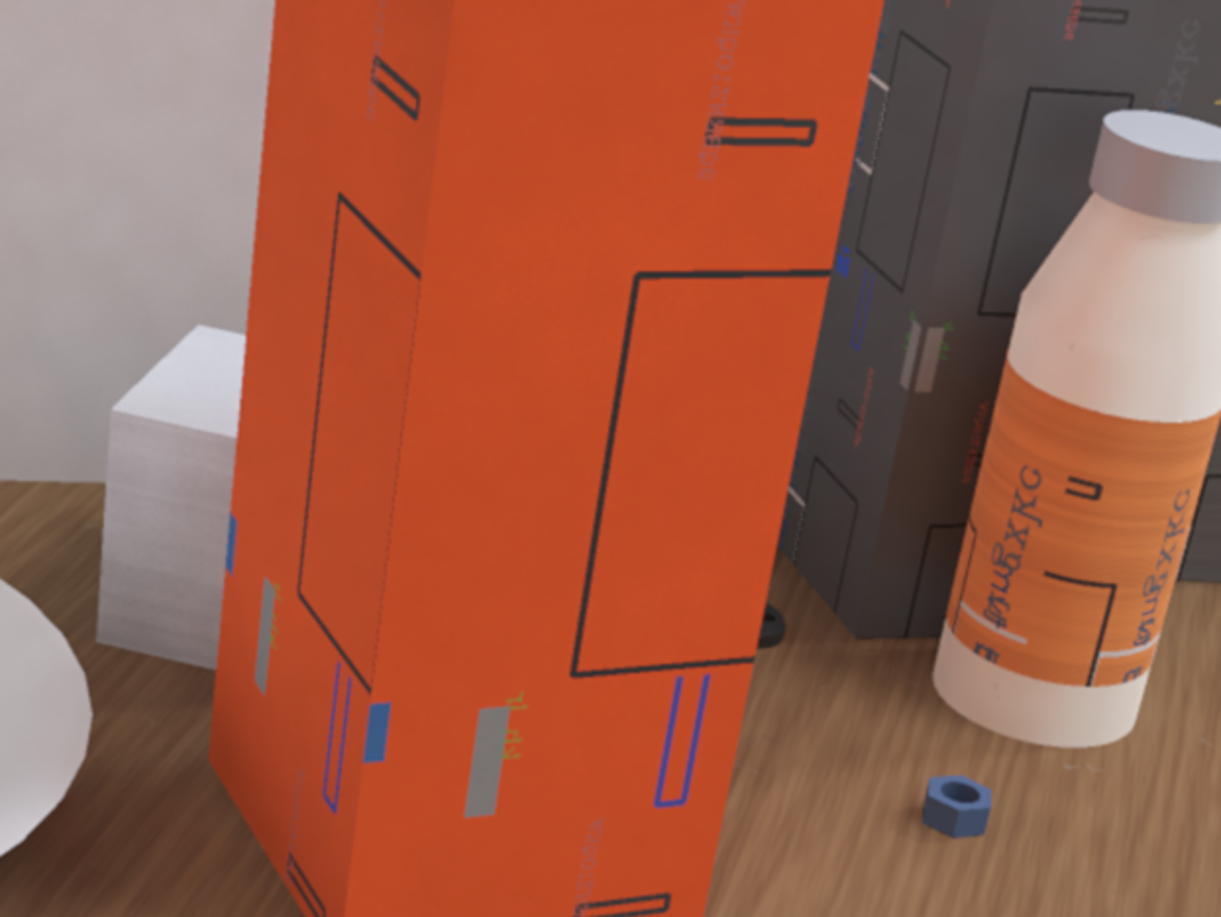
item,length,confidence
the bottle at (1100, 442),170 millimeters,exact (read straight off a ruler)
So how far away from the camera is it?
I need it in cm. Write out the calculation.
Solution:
Physical size = 17.0 cm (from the question)
Opposite edges: (1026, 738), (1181, 117)
Apparent size = √((1181 - 1026)² + (738 - 117)²) = 640 px
Focal length ≈ 2740 px
Distance = focal length × physical size / apparent size = 2740 × 17.0 / 640 = 72.8 cm
